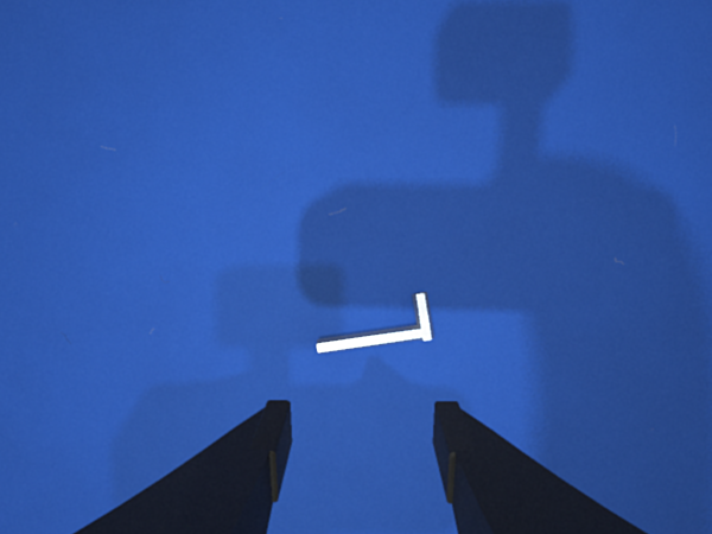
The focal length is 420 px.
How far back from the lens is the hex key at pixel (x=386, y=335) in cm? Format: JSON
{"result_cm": 20.3}
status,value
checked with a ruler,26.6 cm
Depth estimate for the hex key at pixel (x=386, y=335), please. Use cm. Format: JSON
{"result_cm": 26.6}
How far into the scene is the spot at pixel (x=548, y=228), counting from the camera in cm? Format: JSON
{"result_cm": 26.4}
